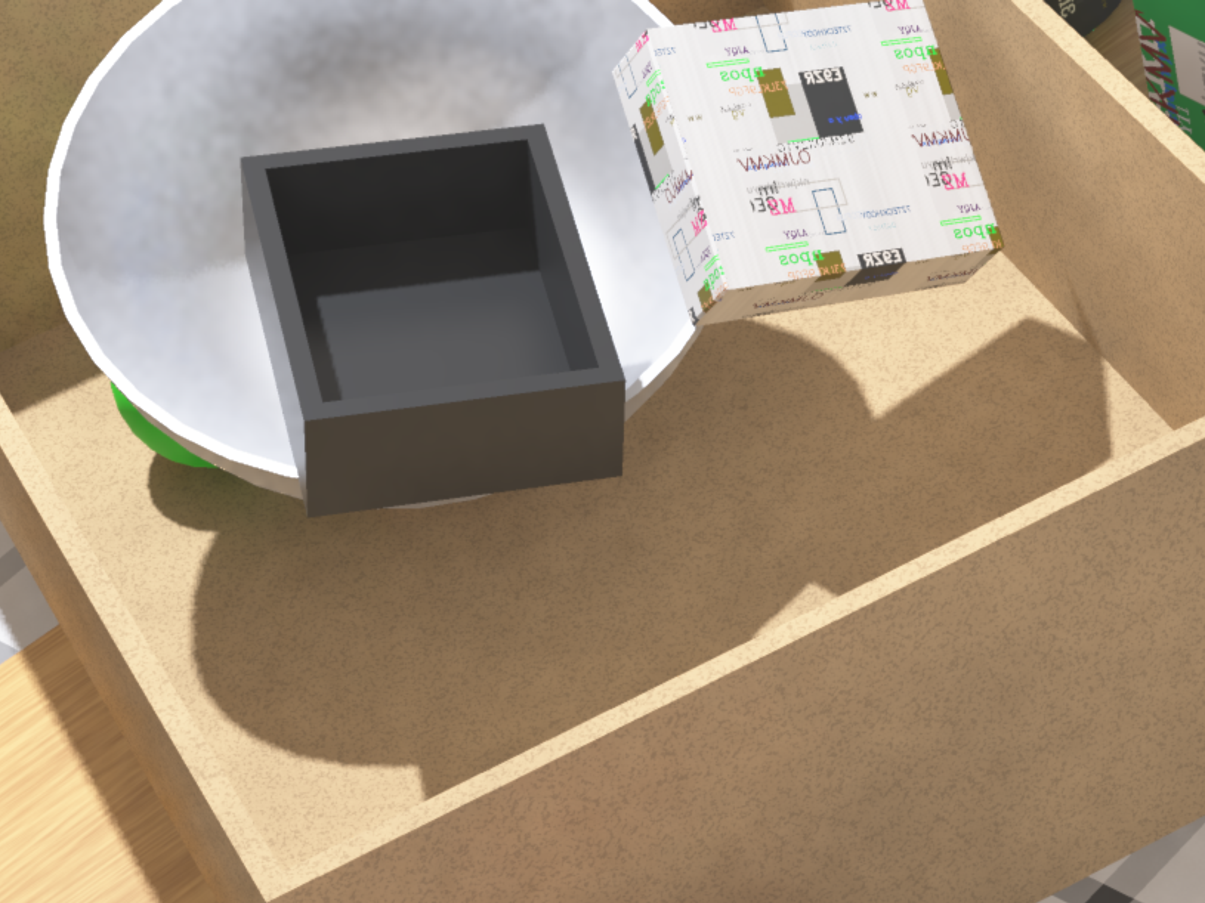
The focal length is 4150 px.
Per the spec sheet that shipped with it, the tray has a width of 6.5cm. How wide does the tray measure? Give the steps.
True size ≈ 6.5 cm (your figure)
Answer: 6.5 cm
